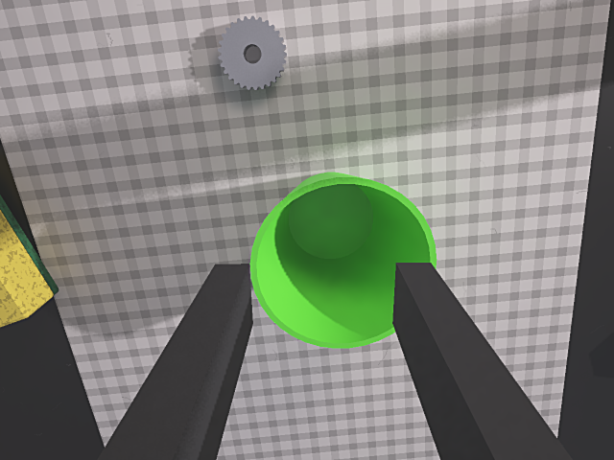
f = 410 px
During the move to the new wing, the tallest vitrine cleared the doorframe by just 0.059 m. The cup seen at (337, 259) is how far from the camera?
roughly 0.273 m
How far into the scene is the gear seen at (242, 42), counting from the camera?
roughly 0.224 m
